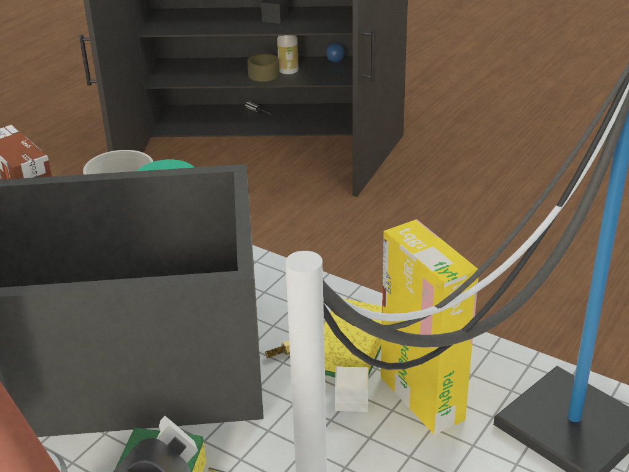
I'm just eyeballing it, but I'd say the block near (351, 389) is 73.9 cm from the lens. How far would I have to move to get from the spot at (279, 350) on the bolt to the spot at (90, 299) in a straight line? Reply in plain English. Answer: They're about 24 cm apart.
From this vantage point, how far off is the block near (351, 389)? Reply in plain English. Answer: 92.4 cm.
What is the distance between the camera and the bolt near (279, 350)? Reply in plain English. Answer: 100.7 cm from the camera.
